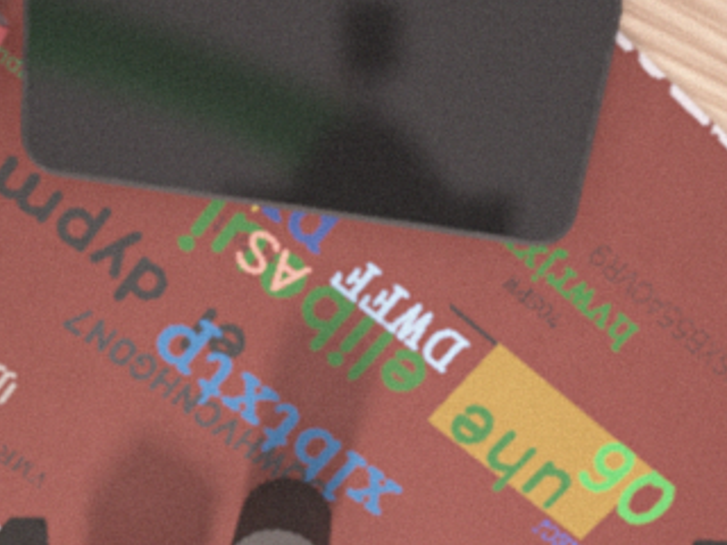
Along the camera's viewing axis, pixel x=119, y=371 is 9.4 in out.
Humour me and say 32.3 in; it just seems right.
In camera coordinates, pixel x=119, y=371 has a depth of 9.4 in.
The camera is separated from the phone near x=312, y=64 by 8.3 in.
